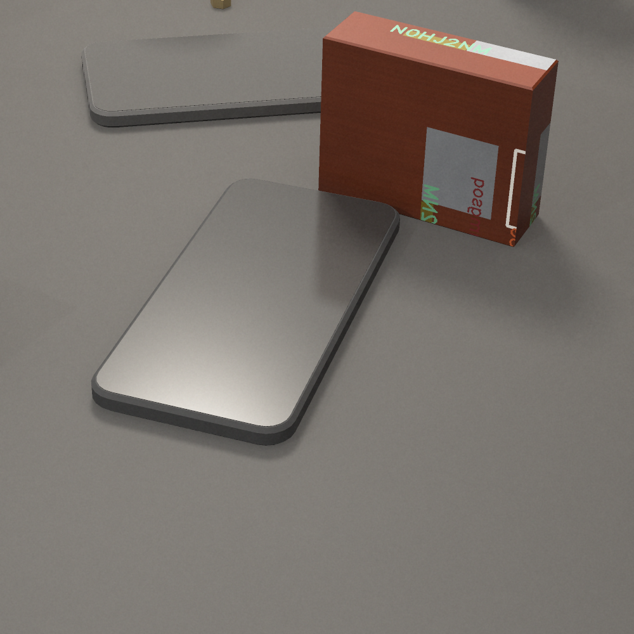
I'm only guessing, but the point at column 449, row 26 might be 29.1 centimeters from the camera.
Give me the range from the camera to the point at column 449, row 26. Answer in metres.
0.794 metres.

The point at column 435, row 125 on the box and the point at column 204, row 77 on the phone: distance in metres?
0.153 metres.

